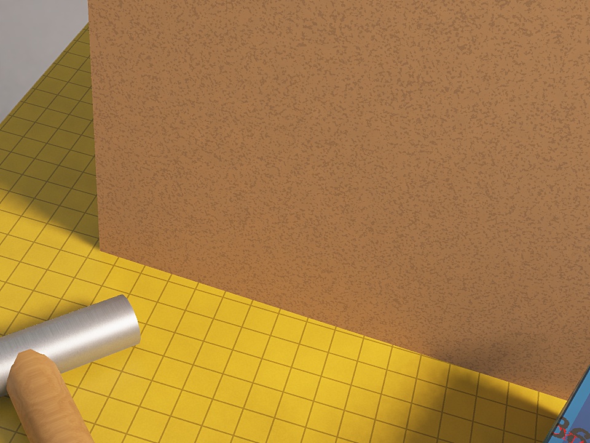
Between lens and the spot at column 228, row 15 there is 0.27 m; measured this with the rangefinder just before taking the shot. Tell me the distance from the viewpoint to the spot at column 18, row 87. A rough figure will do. That's 1.26 m.
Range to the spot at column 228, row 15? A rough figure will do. From what you told me, 0.27 m.
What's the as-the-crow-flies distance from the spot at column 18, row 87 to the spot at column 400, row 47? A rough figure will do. Straight line: 1.09 m.
